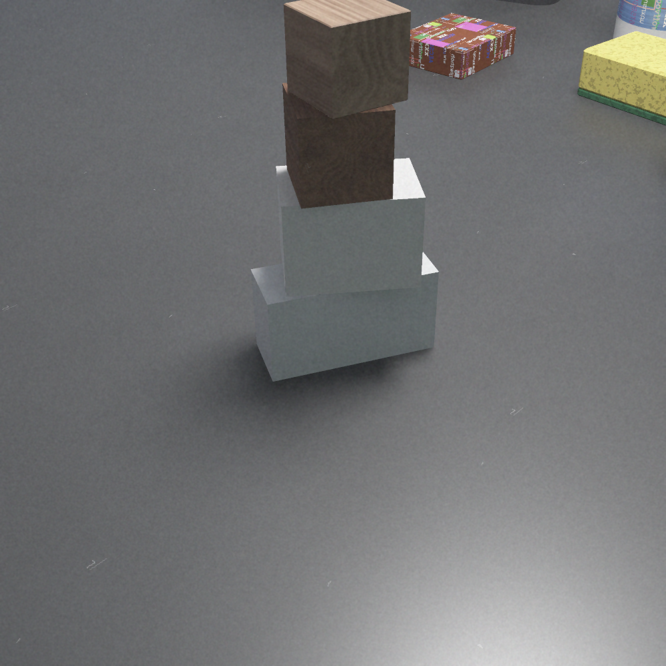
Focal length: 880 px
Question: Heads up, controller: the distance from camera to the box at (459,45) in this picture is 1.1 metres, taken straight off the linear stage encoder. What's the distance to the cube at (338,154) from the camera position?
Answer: 0.54 metres

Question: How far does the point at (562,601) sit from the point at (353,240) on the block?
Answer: 0.25 metres

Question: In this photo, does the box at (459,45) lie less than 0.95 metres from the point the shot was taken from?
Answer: no

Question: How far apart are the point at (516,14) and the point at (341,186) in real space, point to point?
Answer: 0.9 metres

